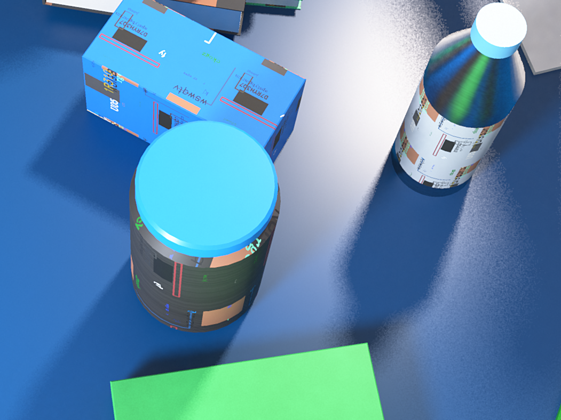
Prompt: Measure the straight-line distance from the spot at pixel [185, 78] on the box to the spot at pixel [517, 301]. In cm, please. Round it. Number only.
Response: 27

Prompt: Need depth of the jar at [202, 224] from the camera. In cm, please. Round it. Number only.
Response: 65

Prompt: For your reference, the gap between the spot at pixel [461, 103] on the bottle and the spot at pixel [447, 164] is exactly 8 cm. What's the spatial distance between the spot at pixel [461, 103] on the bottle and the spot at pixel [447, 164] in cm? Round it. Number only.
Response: 8

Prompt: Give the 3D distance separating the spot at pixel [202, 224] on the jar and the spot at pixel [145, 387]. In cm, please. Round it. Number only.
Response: 14

